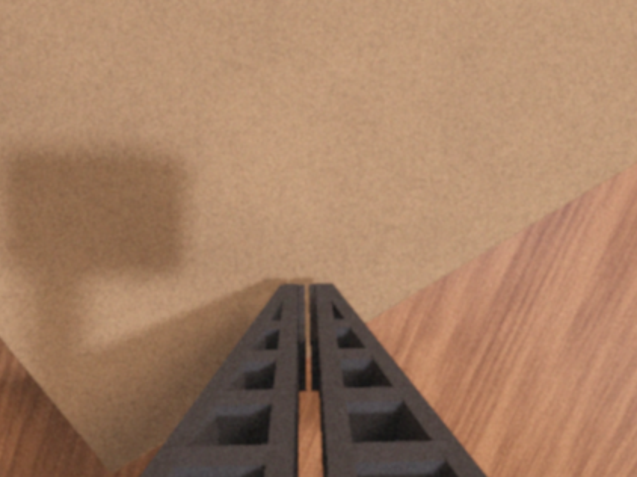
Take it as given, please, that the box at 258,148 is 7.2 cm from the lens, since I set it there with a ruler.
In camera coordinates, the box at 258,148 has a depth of 7.2 cm.
